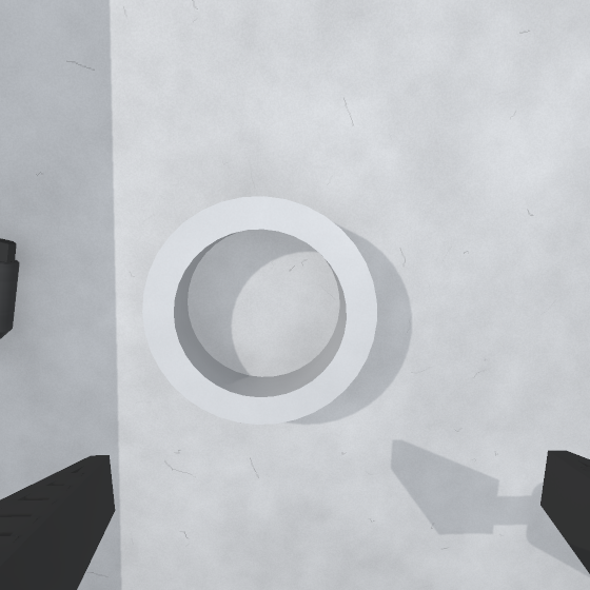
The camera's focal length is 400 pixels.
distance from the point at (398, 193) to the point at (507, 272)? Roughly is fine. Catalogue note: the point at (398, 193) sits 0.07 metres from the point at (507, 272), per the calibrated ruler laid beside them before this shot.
0.07 metres
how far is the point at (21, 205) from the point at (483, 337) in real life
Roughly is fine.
0.24 metres
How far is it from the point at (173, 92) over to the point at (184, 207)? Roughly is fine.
0.05 metres
